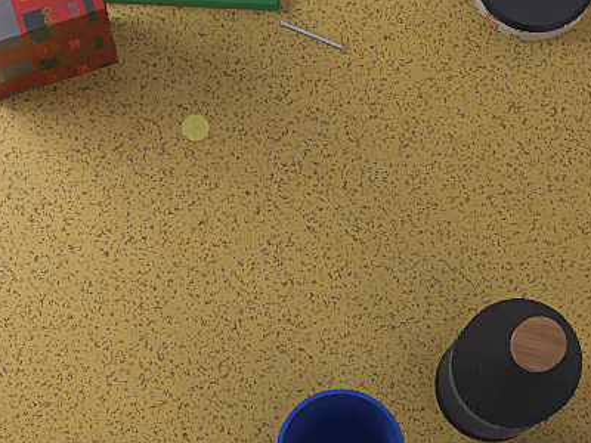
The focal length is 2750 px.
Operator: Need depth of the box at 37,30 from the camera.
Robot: That's 169cm.
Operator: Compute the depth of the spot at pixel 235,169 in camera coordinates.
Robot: It's about 185cm away.
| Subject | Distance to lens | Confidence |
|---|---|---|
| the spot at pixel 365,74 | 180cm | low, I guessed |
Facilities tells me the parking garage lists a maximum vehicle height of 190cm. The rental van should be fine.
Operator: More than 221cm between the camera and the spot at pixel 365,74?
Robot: Nope
